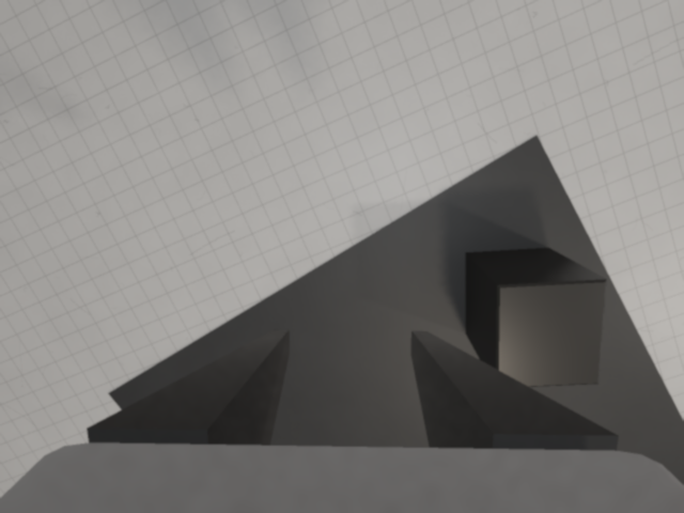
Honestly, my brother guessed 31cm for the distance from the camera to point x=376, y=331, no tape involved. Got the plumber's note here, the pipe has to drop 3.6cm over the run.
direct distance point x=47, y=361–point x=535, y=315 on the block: 30.7cm
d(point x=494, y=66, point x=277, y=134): 12.6cm
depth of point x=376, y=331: 28.3cm
